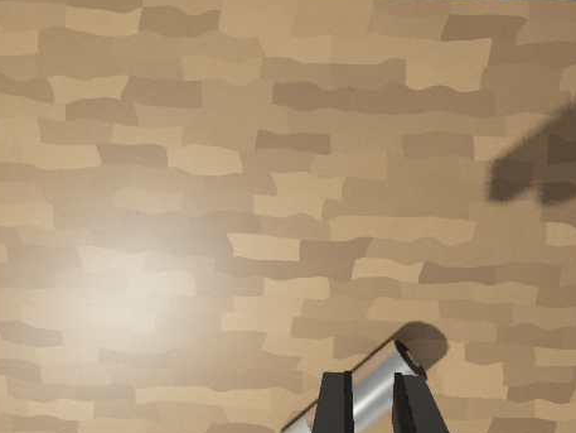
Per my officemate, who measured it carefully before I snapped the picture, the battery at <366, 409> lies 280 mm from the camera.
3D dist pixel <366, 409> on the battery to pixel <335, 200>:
112 mm.
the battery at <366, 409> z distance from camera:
280 mm.
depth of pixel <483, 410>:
304 mm.
